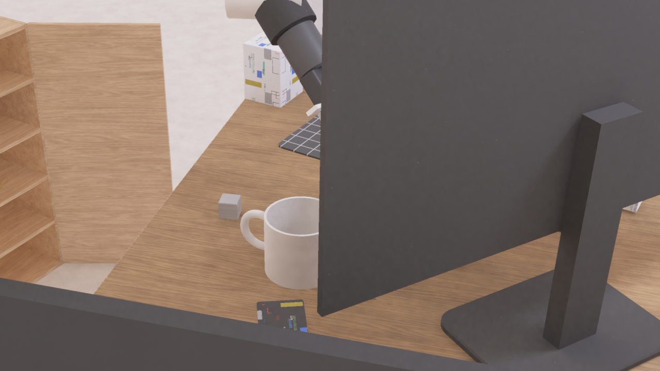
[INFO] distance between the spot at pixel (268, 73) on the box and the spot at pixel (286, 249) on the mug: 0.497 meters
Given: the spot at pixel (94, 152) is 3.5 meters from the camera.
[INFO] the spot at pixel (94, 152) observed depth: 3.5 meters
